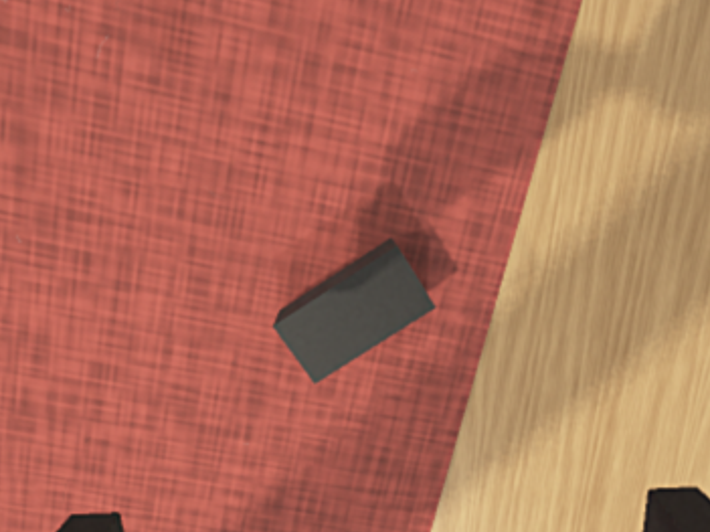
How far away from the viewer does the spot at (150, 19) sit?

About 19.2 cm

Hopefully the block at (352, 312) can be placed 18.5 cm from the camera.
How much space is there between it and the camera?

About 18.7 cm

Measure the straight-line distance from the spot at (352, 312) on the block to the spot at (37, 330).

About 11.6 cm

